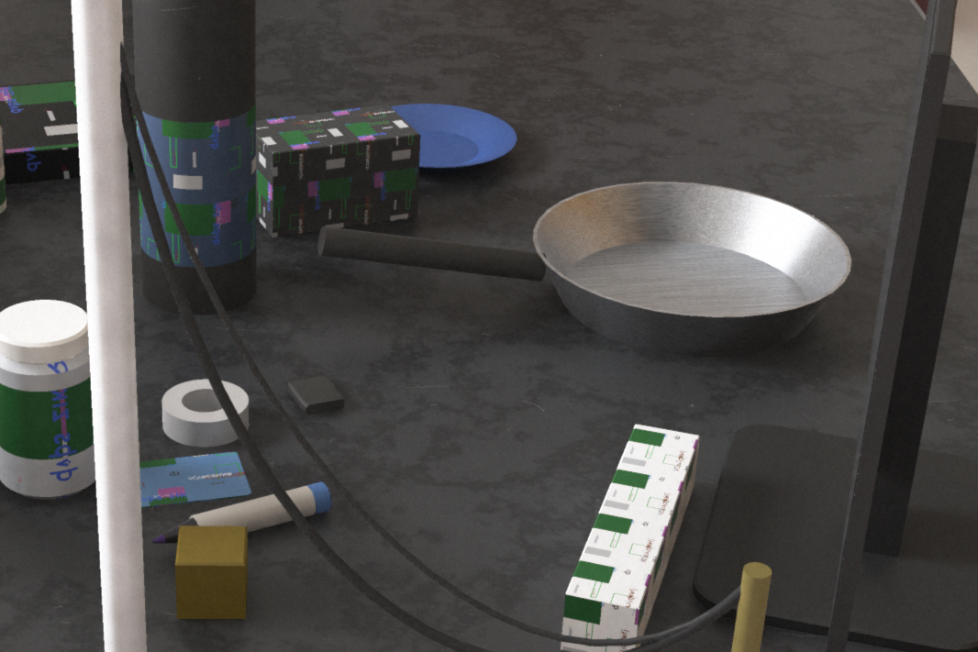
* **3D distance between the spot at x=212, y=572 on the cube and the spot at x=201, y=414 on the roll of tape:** 0.206 m
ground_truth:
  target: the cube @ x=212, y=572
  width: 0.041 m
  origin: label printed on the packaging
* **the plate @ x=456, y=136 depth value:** 1.774 m
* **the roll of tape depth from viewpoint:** 1.296 m
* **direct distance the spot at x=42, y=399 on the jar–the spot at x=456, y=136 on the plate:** 0.689 m
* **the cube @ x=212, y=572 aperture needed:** 0.041 m
